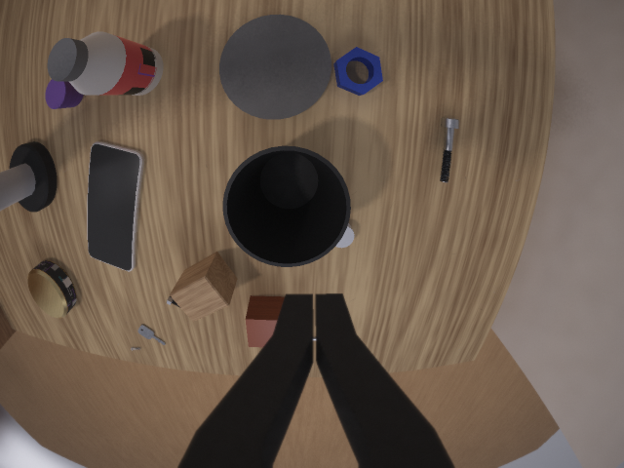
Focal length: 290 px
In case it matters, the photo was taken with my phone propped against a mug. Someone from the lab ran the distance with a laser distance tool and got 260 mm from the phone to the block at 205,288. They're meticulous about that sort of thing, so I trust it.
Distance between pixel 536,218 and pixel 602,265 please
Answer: Around 159 mm
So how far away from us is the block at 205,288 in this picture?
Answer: 260 mm
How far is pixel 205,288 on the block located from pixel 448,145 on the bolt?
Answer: Around 274 mm
